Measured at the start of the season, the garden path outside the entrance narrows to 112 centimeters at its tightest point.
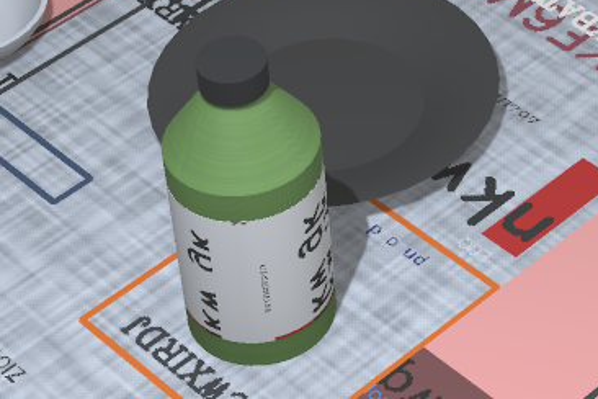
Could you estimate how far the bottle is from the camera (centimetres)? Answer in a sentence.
The z-distance from the camera to the bottle is 97.1 centimeters.

